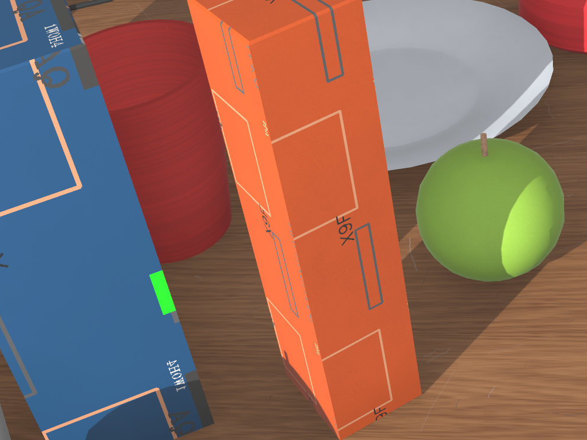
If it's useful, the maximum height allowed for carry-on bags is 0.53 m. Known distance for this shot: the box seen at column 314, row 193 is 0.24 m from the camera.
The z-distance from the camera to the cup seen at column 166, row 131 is 0.327 m.
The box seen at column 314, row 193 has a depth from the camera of 0.24 m.
